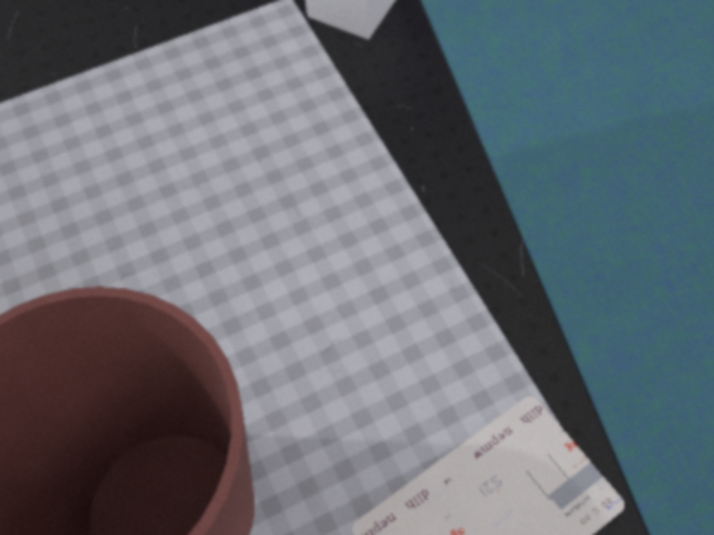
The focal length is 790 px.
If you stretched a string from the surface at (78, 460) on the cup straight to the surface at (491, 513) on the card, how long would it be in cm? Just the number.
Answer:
14.6
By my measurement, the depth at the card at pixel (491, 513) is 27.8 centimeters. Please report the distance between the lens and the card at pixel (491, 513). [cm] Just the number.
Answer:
27.8
